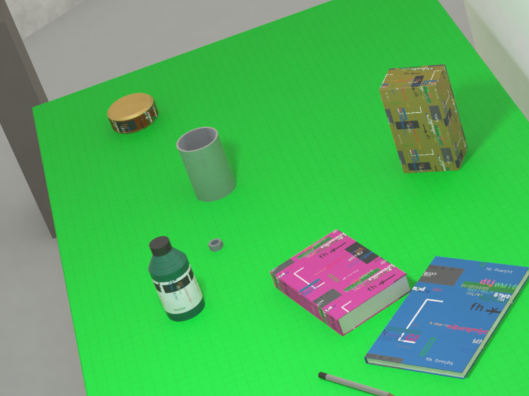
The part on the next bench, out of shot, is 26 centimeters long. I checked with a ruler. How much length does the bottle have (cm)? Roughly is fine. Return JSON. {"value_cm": 13}
